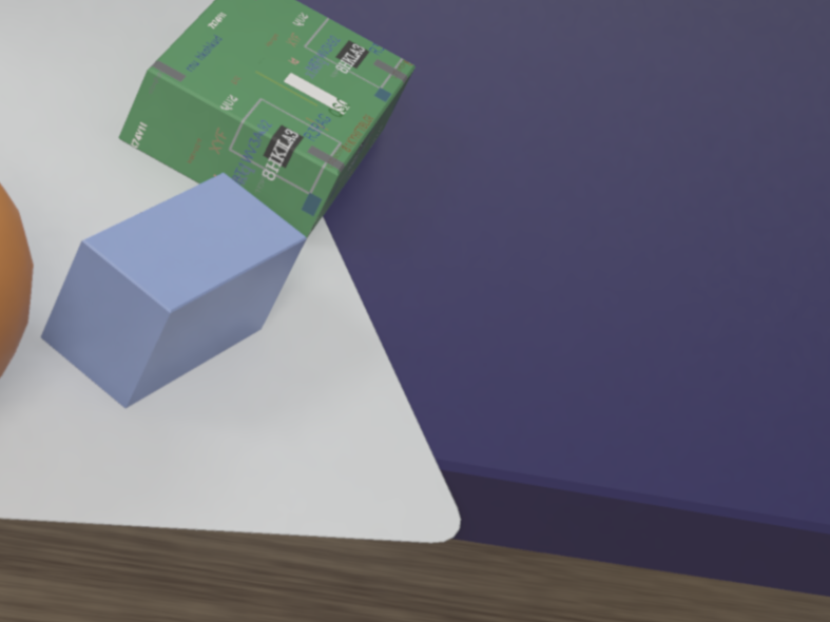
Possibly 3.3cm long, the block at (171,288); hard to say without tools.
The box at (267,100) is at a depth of 68.7cm.
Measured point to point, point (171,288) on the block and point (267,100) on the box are 12.4cm apart.
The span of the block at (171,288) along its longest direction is 7.5cm.
